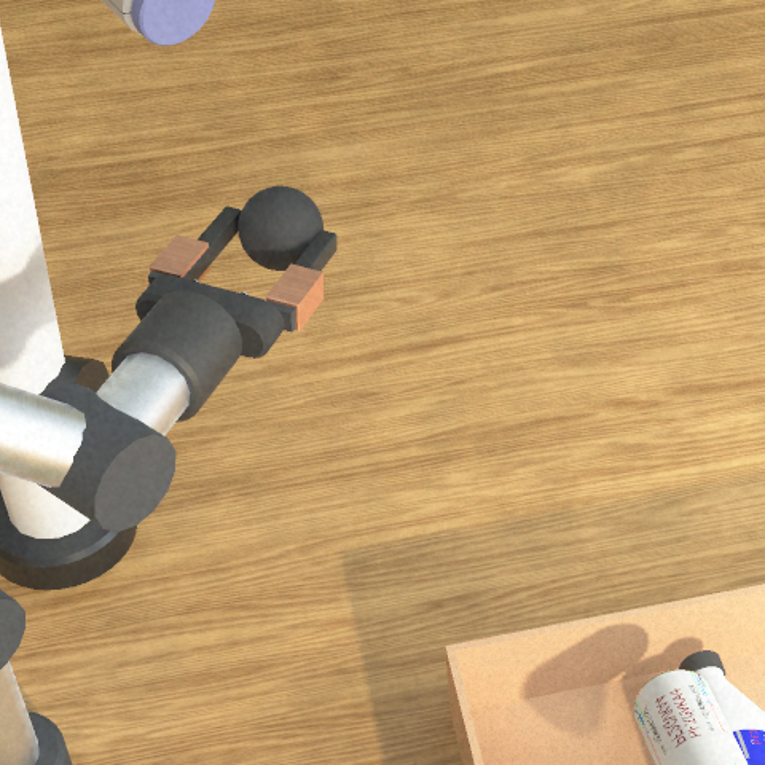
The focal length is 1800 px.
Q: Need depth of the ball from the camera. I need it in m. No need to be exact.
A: 1.18
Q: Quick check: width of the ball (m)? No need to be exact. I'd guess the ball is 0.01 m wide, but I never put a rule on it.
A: 0.05
